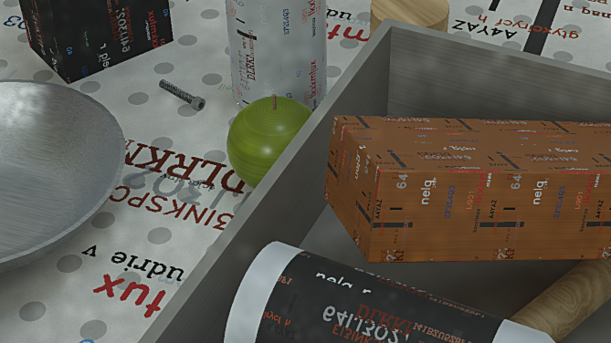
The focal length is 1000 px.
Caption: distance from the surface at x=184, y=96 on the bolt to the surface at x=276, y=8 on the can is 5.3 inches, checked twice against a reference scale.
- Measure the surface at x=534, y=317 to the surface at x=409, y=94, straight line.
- 9.7 inches
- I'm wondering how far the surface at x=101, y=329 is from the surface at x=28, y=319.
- 2 inches
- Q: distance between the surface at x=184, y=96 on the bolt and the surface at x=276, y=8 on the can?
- 5.3 inches
